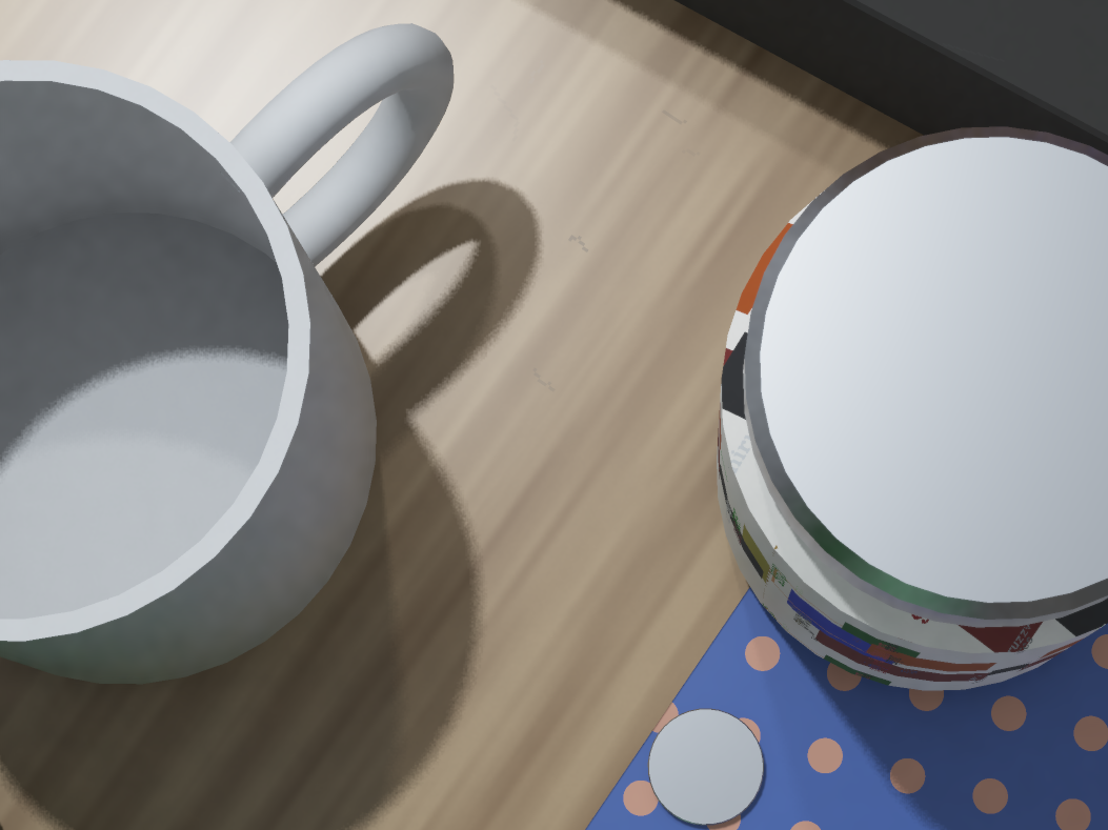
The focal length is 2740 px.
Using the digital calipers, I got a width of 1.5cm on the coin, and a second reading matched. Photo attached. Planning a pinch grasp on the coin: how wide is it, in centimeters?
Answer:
1.5cm
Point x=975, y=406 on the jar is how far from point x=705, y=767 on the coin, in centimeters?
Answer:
Straight line: 9cm.
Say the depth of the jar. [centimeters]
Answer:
28.7cm.
